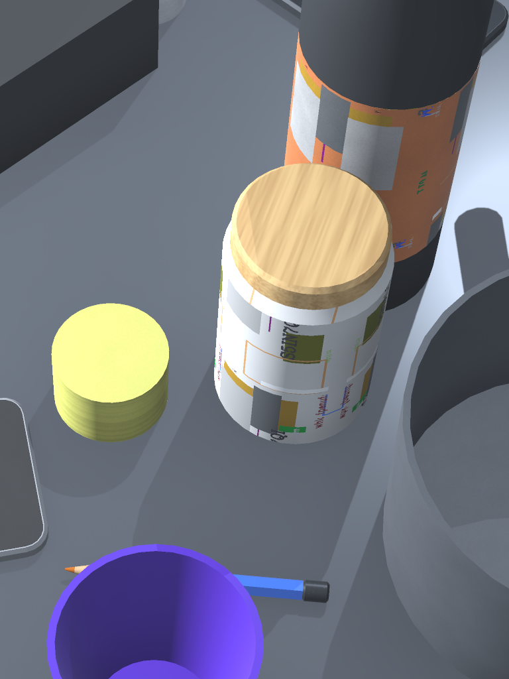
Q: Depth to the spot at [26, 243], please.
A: 914 mm.
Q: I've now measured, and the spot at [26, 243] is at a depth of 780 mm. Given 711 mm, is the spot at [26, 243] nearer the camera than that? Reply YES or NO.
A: NO.
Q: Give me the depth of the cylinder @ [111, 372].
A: 715 mm.
